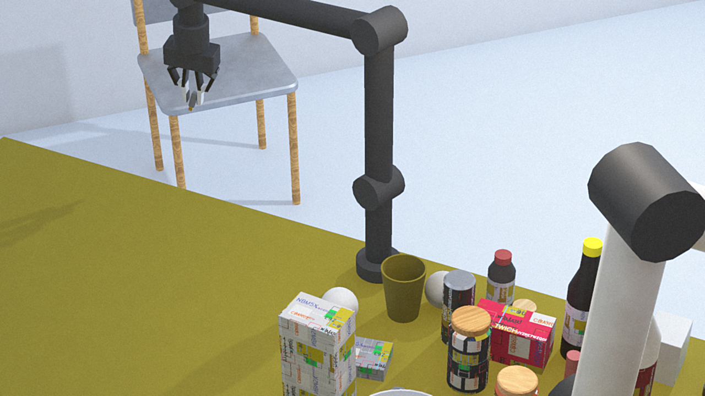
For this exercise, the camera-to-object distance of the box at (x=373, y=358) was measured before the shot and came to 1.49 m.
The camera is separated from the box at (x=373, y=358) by 1.49 m.
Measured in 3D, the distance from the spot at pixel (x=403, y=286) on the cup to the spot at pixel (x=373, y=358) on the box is 0.11 m.
